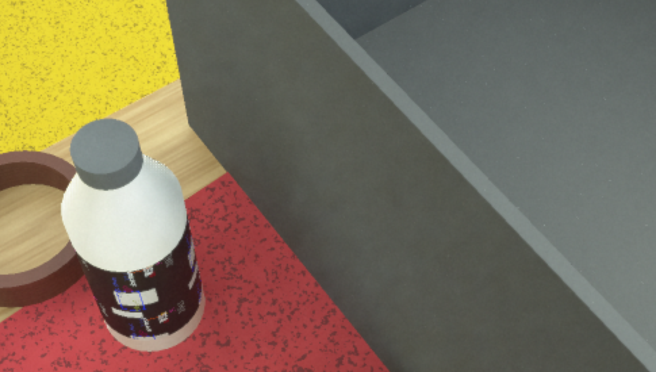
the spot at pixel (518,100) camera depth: 65.1 cm
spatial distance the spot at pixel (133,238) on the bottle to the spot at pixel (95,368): 12.2 cm
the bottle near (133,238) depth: 46 cm
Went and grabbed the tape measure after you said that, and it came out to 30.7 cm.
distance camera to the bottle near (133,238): 30.7 cm
